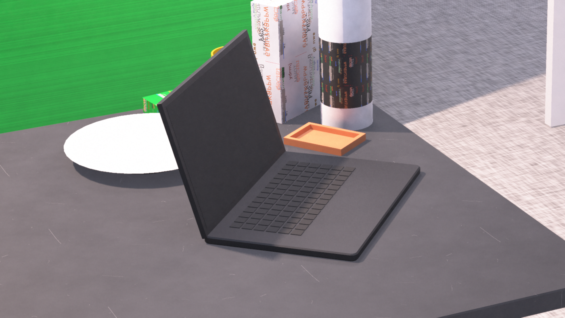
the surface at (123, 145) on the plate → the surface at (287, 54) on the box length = 0.32 m
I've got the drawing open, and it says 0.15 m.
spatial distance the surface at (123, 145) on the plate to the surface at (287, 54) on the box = 0.15 m
